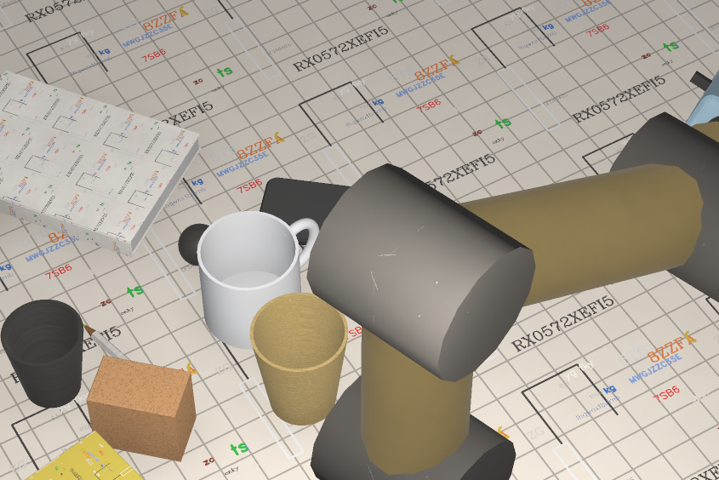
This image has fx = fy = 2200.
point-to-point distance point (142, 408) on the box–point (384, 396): 1.2 feet
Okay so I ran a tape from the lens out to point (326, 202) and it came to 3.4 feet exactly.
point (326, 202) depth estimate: 3.4 feet
